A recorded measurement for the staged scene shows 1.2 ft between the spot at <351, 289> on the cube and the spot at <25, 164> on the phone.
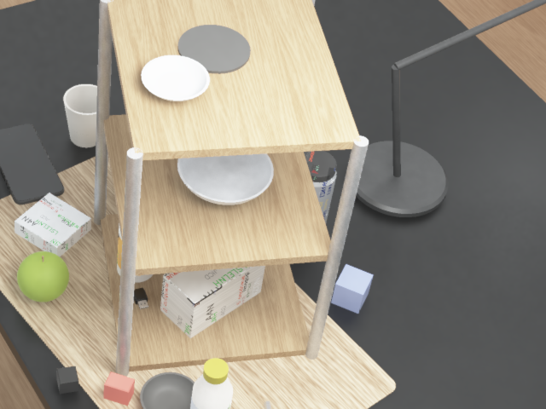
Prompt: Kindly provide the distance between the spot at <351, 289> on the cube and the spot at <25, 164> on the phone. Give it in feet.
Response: 1.2 ft

